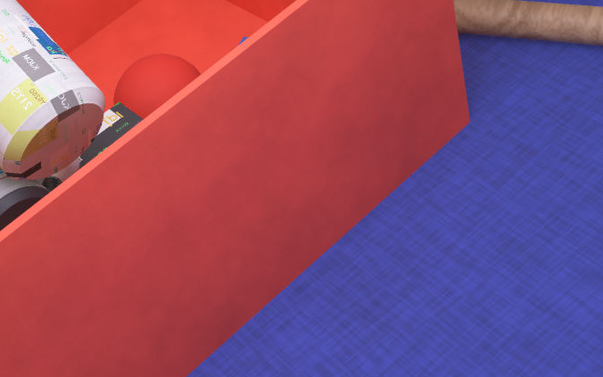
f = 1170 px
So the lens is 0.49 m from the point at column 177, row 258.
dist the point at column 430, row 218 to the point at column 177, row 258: 0.14 m.
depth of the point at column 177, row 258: 0.49 m.
